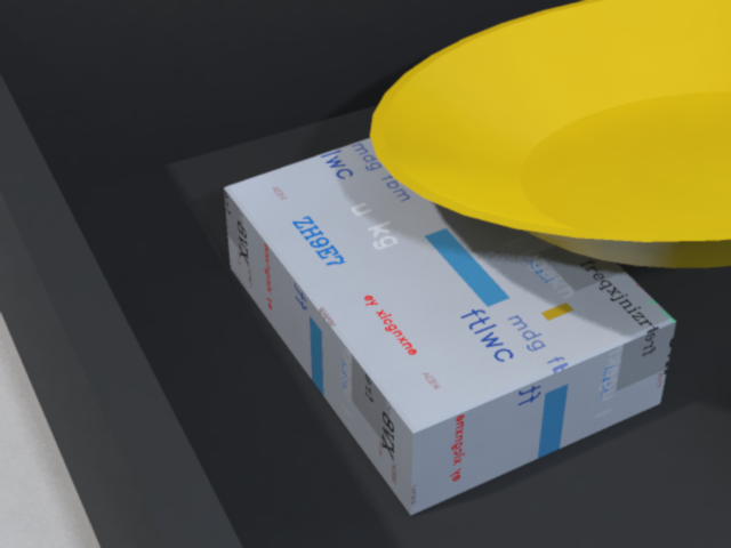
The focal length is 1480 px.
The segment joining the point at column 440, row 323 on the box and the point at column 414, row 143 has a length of 47 mm.
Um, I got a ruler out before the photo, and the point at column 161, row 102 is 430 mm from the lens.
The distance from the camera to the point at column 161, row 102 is 430 mm.
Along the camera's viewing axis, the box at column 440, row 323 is 351 mm out.
